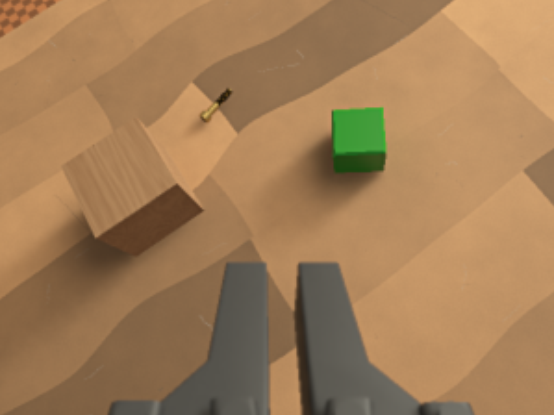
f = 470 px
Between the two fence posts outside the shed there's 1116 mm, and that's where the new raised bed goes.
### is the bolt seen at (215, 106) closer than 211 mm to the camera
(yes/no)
no

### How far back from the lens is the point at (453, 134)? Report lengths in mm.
274 mm

